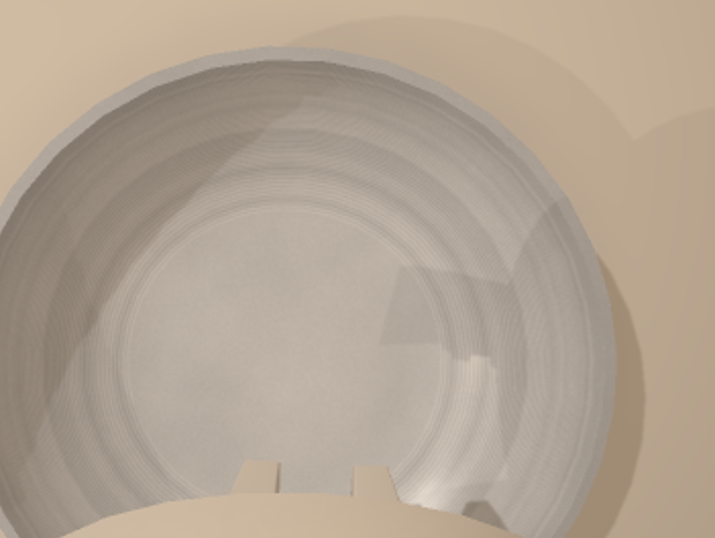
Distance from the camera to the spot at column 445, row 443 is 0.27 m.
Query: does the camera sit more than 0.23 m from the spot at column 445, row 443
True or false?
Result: true
